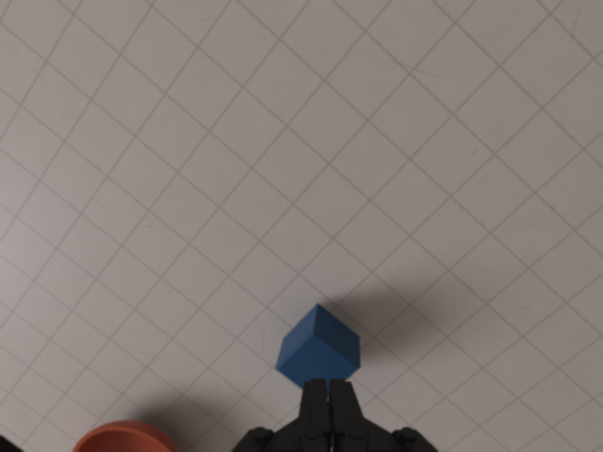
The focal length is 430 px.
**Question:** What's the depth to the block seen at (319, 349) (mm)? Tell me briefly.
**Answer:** Estimated at 238 millimetres.

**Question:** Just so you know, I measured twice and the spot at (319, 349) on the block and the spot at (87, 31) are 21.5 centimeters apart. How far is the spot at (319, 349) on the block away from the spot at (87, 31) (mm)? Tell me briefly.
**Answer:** I get 215 millimetres.

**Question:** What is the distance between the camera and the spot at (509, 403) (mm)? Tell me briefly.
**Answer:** 272 millimetres.

